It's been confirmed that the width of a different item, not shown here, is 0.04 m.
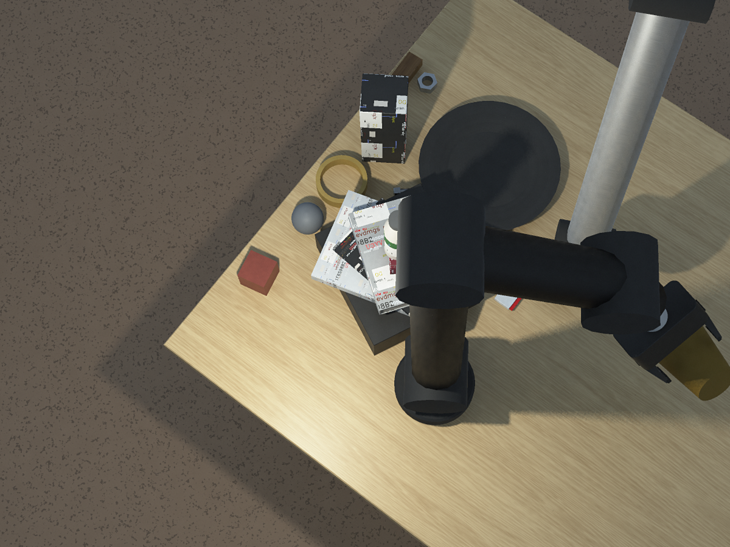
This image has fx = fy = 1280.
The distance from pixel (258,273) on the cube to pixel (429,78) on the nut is 0.49 m.
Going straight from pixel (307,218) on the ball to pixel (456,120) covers 0.33 m.
